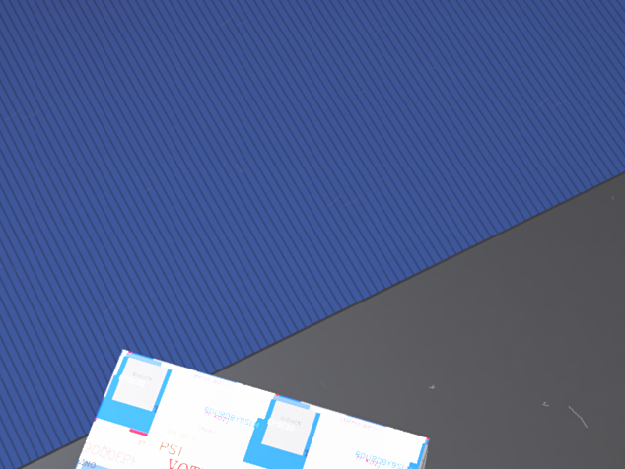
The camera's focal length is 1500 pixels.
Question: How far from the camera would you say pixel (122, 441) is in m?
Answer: roughly 0.579 metres

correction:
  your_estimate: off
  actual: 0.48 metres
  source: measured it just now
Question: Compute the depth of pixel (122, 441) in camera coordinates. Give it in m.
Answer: 0.48 metres

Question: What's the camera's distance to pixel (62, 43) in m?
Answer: roughly 1.399 metres

